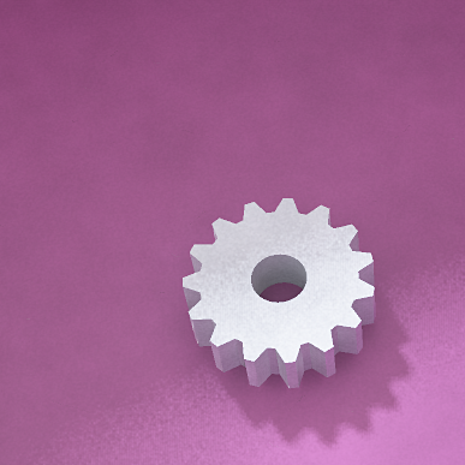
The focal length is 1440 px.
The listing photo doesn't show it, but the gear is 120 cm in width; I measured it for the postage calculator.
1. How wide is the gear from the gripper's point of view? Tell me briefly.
I think there's been a mix-up: it looks like 4.6 cm, not 120 cm.
